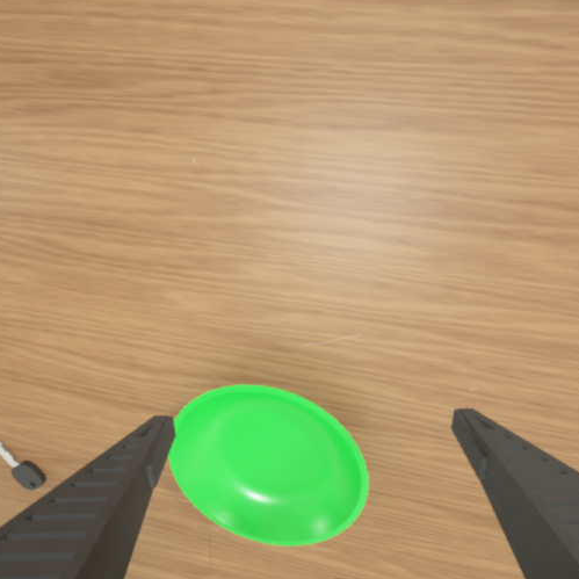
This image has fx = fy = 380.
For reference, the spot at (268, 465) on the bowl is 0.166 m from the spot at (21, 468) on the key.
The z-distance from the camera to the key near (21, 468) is 0.246 m.
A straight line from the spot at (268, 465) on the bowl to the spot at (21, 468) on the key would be 0.166 m long.
